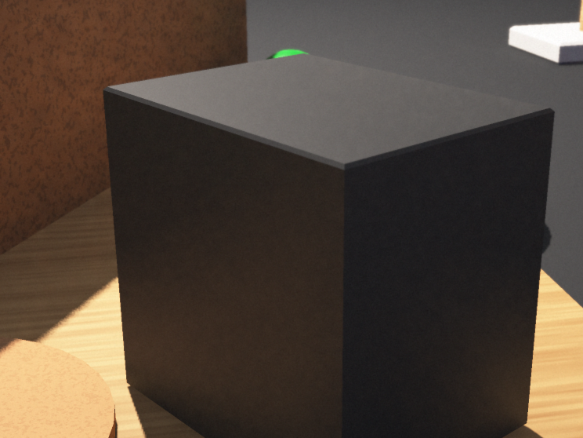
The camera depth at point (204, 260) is 0.22 m.
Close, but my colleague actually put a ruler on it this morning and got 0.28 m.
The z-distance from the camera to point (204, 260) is 0.28 m.
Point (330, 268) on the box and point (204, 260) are 0.05 m apart.
